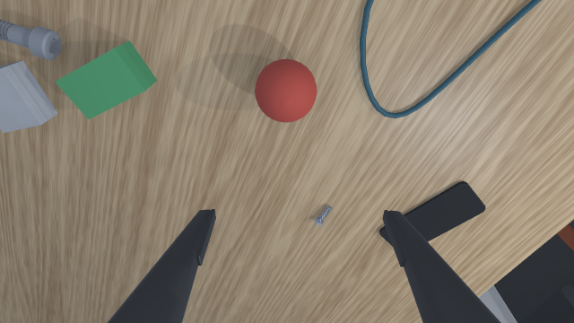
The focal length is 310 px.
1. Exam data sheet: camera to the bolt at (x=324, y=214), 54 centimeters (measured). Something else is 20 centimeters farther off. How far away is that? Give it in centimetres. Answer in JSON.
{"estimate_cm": 74}
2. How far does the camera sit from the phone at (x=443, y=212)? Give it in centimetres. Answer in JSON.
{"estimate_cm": 53.6}
